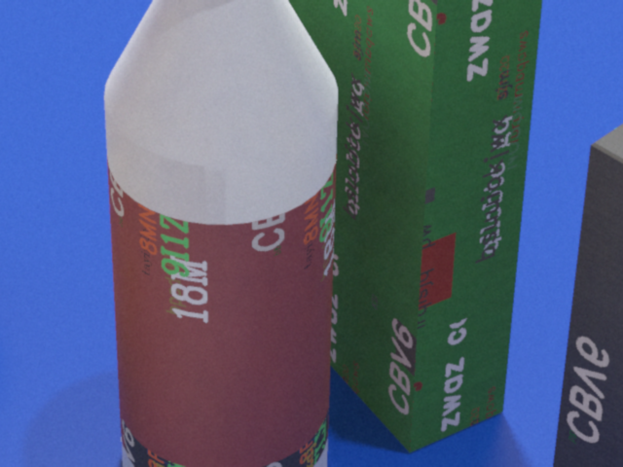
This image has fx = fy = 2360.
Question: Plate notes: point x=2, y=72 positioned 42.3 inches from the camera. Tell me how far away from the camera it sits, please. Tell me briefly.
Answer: It's 42.3 inches away.

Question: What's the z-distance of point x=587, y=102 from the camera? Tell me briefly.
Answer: That's 41.9 inches.

